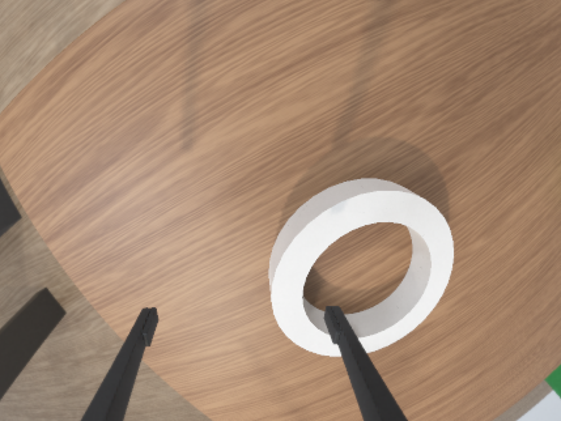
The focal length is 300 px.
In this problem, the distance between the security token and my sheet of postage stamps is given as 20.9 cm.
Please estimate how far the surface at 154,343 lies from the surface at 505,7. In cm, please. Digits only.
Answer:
33.9
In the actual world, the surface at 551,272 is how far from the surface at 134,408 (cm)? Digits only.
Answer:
205.6
